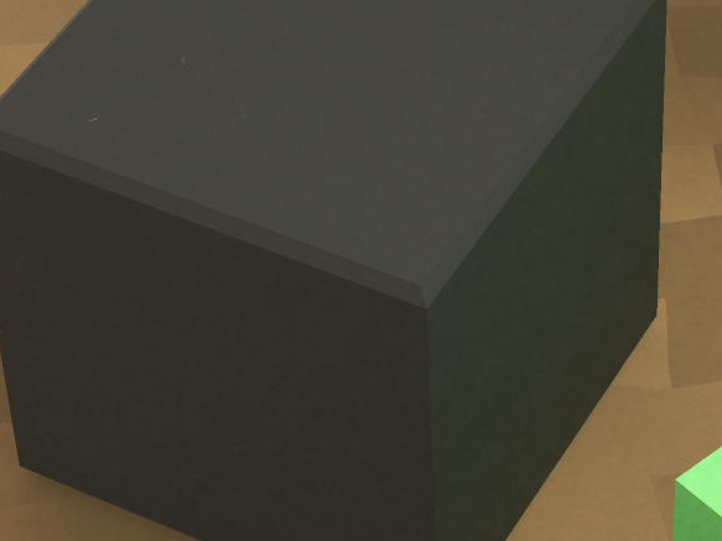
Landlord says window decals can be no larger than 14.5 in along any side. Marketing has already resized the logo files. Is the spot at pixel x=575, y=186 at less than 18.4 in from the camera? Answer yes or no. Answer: yes
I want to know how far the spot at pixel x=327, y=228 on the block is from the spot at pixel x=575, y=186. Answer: Around 1.3 in.
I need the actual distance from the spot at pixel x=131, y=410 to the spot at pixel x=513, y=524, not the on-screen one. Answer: My estimate is 1.7 in.
